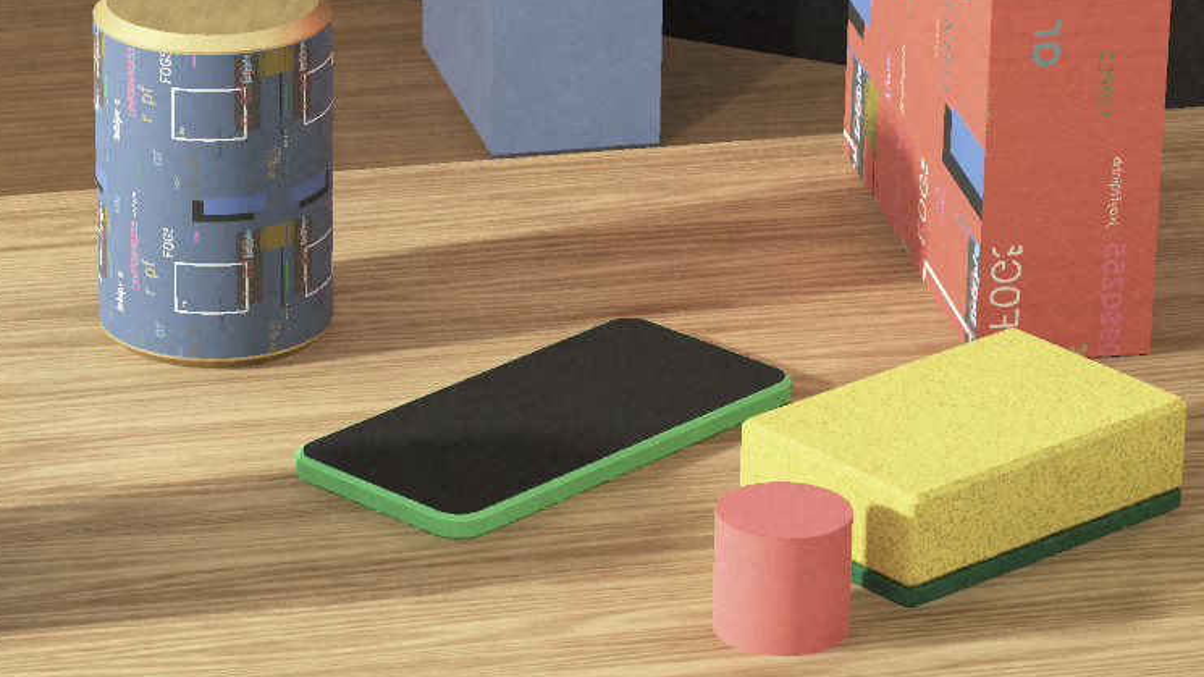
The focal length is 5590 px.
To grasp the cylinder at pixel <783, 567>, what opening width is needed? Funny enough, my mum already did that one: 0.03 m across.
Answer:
The answer is 0.03 m.
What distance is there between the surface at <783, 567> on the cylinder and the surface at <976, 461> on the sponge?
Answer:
I get 0.06 m.
